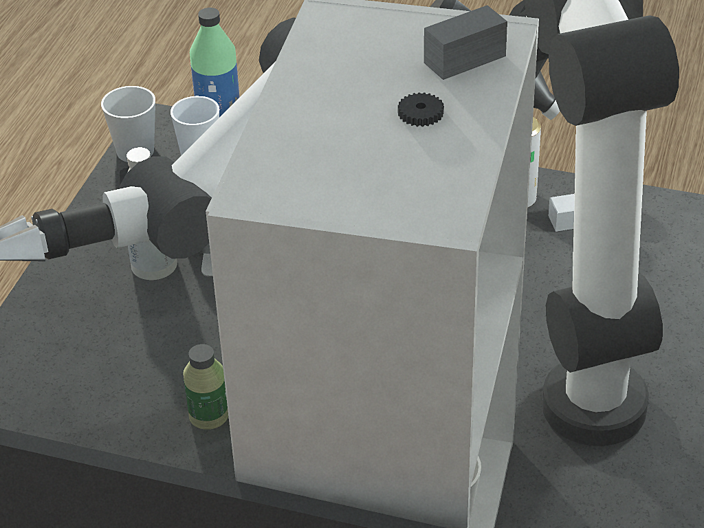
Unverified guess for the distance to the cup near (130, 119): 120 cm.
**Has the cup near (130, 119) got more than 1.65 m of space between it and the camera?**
Yep.

